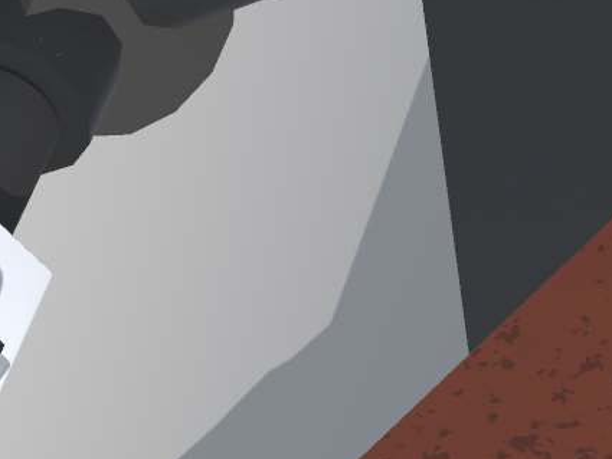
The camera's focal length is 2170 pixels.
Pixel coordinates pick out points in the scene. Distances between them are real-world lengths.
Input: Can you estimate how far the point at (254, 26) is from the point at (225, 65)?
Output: 26 mm.
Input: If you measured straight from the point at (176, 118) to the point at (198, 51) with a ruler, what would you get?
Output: 316 mm.
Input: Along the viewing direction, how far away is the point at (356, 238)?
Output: 1264 mm.
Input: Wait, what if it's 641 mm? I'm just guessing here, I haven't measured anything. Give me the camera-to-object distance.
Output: 1264 mm.
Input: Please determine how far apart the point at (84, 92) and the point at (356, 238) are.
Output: 533 mm.
